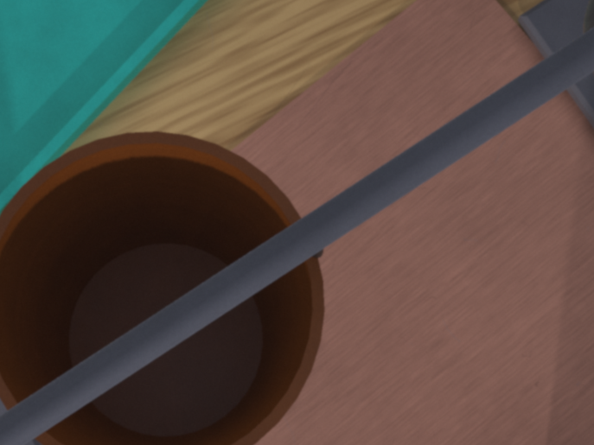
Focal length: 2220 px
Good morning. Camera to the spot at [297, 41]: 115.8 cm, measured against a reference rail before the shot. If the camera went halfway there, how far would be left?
57.9 cm
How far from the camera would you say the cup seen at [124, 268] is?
76.4 cm
